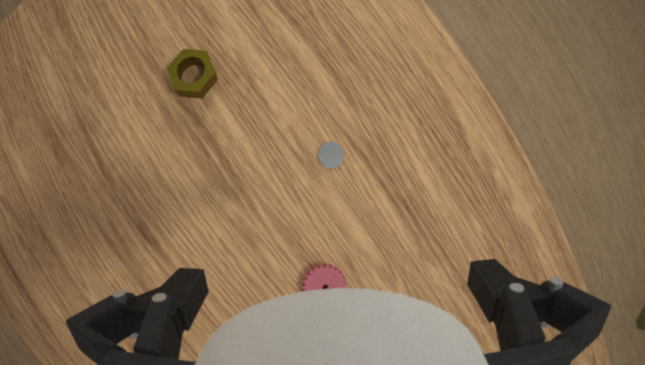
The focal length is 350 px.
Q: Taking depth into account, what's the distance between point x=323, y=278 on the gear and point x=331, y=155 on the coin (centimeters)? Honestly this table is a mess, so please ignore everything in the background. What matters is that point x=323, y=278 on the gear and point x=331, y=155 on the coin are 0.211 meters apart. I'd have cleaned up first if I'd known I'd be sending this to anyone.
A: 21.1 centimeters
